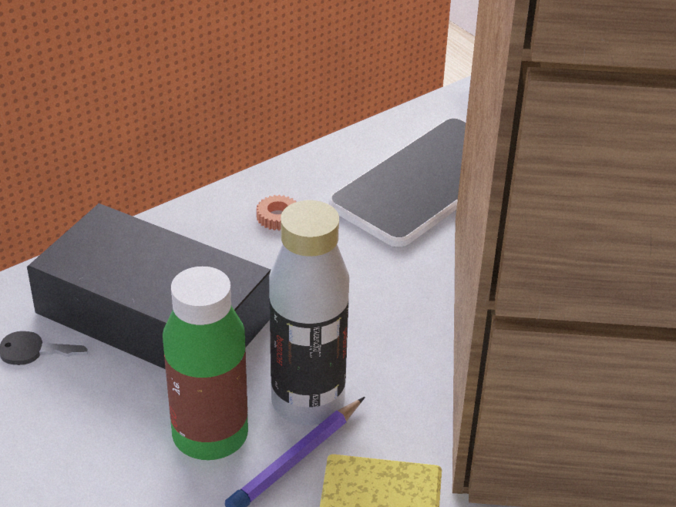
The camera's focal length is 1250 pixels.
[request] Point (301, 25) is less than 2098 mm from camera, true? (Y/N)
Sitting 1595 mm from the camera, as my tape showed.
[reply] Y.
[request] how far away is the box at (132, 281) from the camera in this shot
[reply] 871 mm from the camera.
